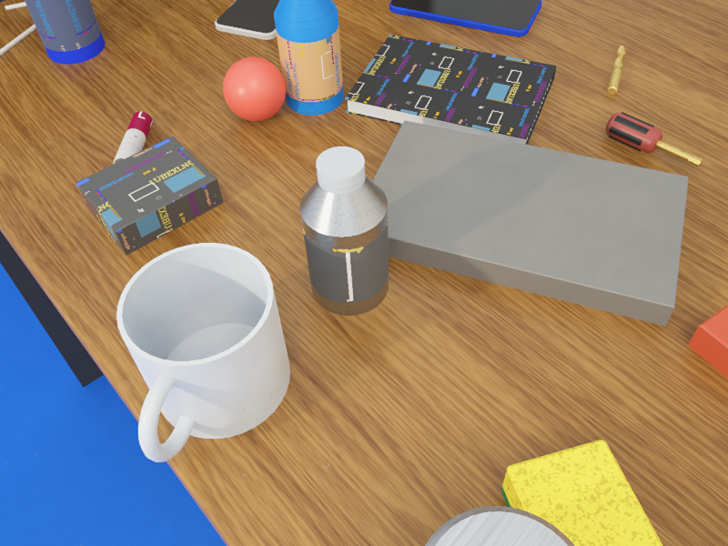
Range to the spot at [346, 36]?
74.1 cm.
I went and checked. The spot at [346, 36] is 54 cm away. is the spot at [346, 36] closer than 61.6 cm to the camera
Yep.
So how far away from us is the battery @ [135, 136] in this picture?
45 cm.
